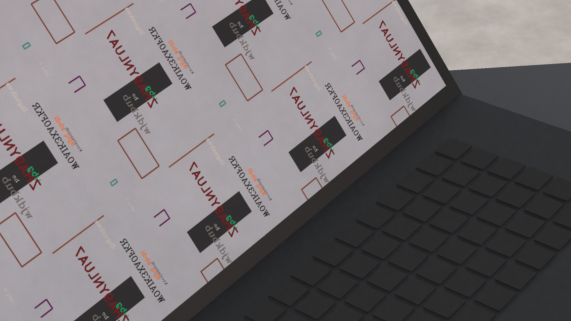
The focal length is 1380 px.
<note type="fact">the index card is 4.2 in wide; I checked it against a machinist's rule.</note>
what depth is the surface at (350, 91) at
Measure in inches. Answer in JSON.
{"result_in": 32.5}
